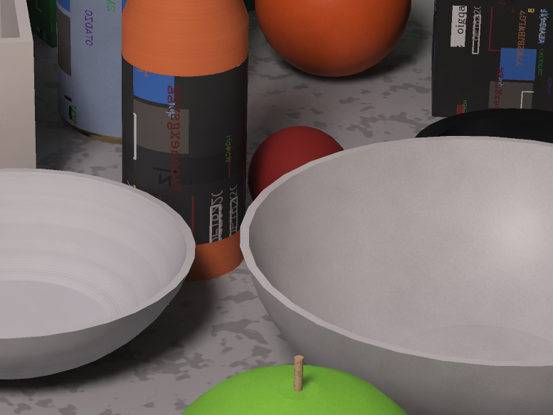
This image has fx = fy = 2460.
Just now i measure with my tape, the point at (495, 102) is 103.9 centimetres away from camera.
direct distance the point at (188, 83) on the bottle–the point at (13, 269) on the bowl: 9.6 centimetres
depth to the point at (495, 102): 103.9 centimetres
